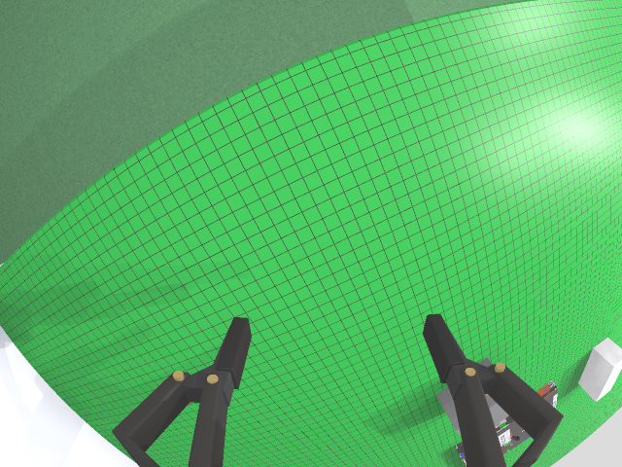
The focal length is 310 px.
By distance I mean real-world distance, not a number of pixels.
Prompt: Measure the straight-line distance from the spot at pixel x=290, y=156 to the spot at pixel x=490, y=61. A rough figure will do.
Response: 0.17 meters.

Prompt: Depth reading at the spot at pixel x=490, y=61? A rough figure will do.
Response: 0.19 meters.

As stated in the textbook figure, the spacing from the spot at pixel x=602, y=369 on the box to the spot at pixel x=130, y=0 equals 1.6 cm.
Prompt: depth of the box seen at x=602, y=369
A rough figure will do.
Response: 0.31 meters.

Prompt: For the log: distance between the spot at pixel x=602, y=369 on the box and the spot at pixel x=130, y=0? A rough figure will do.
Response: 1.6 cm can't be right. It looks like about 1.65 meters.

